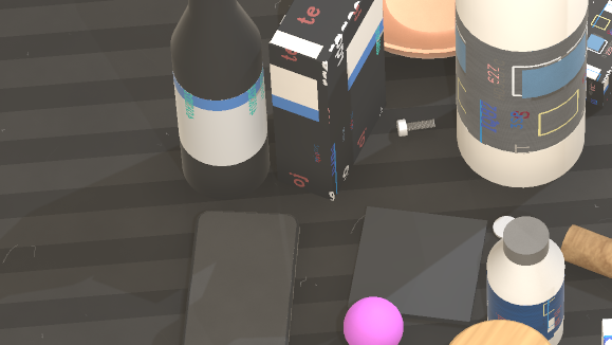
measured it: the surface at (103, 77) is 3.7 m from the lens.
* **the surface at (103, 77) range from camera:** 3.7 m.
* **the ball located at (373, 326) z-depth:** 3.5 m.
